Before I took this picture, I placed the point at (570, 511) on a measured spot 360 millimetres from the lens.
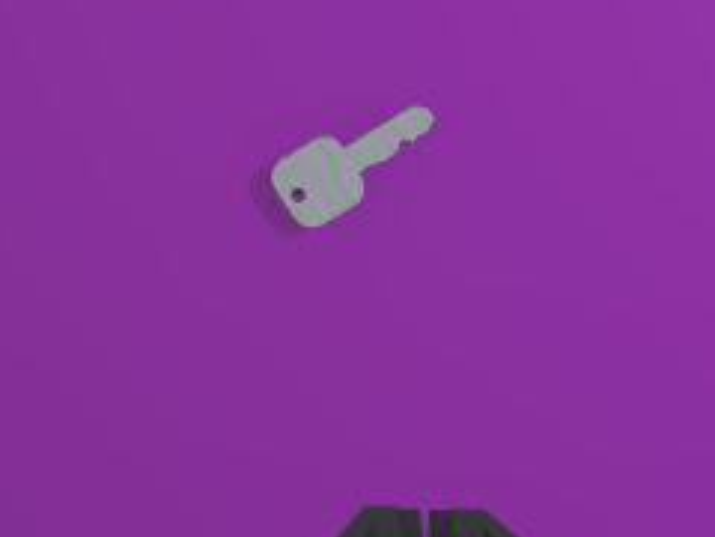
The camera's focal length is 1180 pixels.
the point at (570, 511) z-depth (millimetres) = 360
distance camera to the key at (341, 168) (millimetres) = 320
